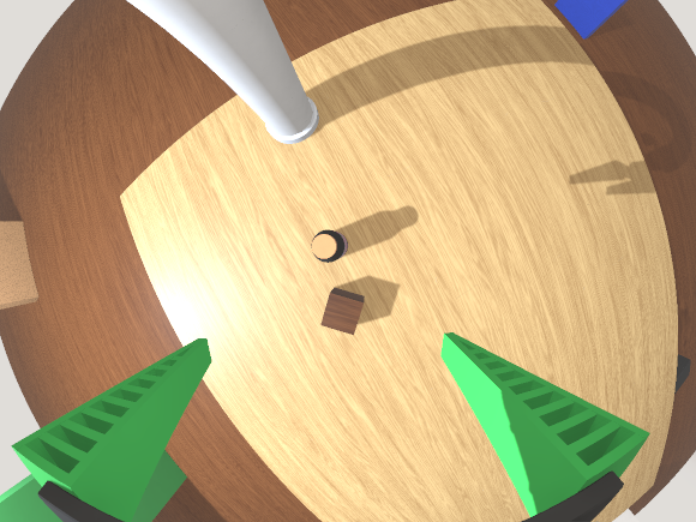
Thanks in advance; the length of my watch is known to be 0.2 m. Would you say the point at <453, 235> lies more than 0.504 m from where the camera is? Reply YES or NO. NO.
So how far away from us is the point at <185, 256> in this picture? The depth is 0.466 m.
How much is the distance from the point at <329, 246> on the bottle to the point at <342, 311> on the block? Just about 0.108 m.
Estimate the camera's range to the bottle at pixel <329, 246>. Looks like 0.341 m.
